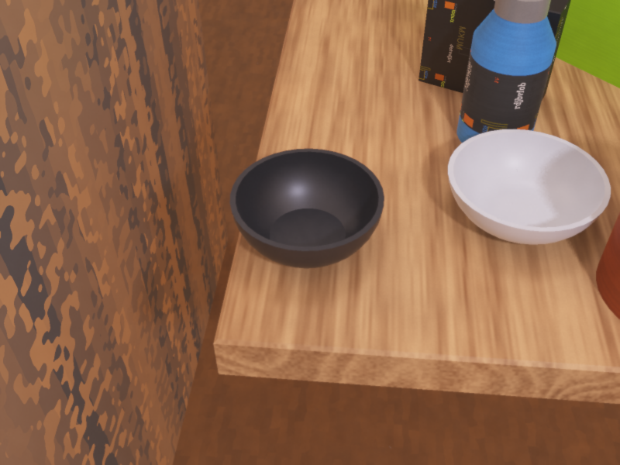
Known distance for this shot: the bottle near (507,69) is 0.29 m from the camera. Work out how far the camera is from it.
Depth: 0.29 m.
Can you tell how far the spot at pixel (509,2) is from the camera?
The camera is 0.279 m from the spot at pixel (509,2).
